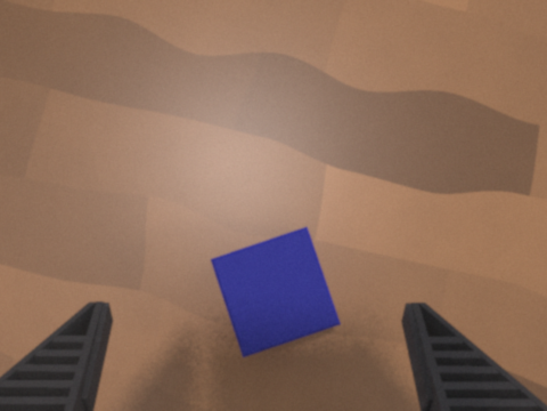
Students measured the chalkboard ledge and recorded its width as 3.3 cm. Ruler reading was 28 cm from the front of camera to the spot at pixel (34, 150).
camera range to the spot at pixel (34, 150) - 28 cm
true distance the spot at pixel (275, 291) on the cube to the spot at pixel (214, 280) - 4.7 cm
